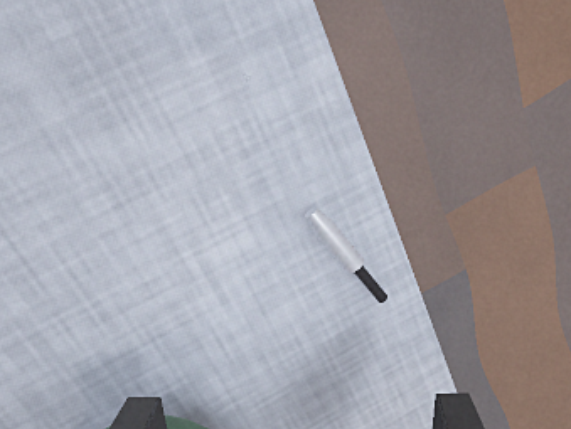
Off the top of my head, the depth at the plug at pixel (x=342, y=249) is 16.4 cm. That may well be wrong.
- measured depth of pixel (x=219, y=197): 17.2 cm.
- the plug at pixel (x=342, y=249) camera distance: 17.8 cm.
